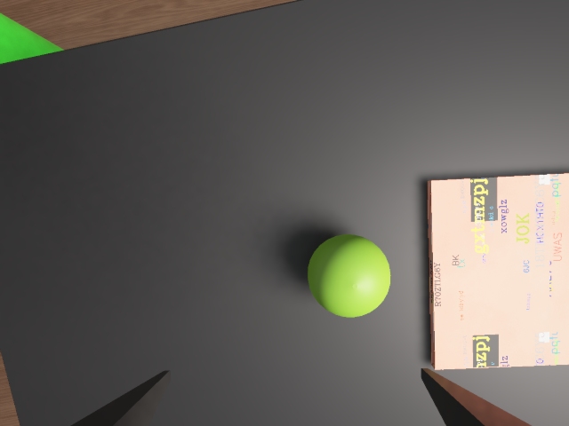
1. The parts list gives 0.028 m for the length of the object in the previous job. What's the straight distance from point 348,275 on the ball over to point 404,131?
I'd say 0.128 m.
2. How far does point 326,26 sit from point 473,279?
Straight line: 0.229 m.
